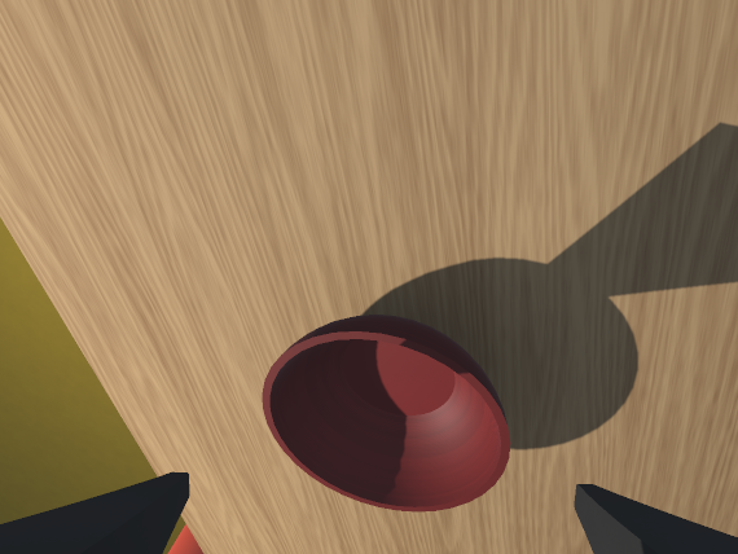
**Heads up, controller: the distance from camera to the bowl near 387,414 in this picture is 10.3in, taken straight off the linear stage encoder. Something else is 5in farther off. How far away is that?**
15.3in

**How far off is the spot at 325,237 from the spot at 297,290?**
1.4in

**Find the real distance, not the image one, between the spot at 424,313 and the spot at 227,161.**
4.4in

